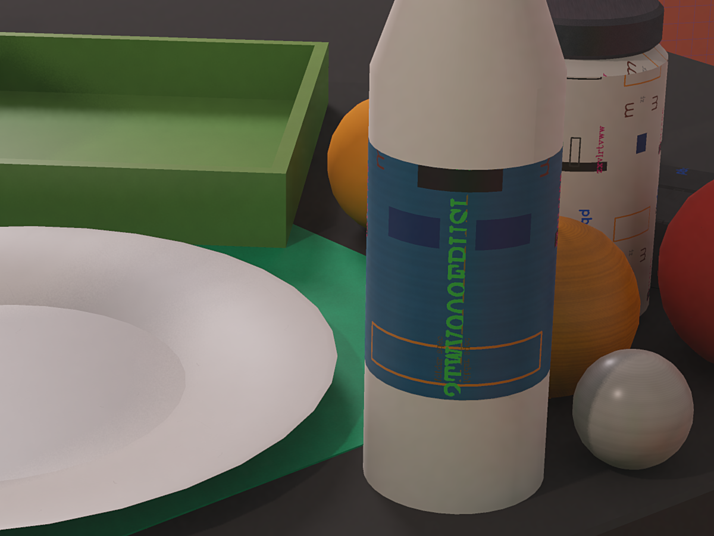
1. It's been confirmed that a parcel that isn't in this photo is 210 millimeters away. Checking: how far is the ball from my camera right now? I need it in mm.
584 millimeters or so.
